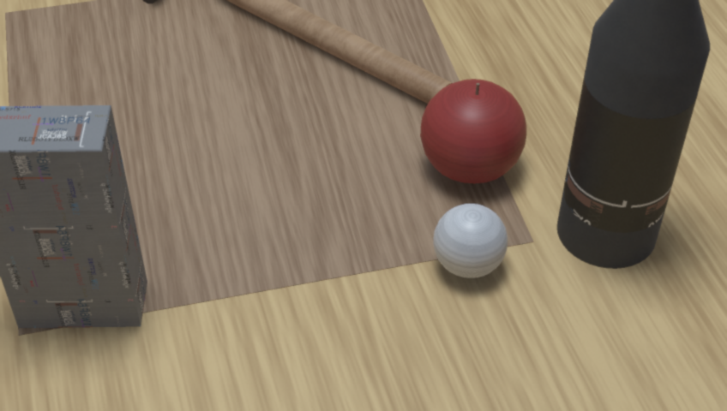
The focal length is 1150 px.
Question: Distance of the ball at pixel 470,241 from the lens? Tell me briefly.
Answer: It's 811 mm away.

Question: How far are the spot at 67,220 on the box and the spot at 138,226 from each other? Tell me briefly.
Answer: approx 150 mm

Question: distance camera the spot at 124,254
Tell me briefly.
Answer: I'd estimate 760 mm.

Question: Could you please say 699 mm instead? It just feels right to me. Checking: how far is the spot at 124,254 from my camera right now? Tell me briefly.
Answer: Approximately 760 mm.

